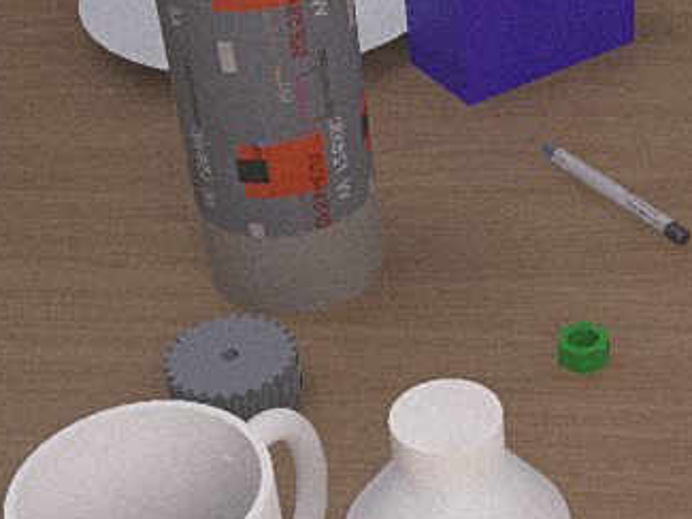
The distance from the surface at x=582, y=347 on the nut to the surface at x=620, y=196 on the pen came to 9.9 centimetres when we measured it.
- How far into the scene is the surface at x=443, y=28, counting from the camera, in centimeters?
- roughly 82.7 centimetres
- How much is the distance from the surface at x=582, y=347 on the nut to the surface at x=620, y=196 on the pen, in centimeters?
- 9.9 centimetres
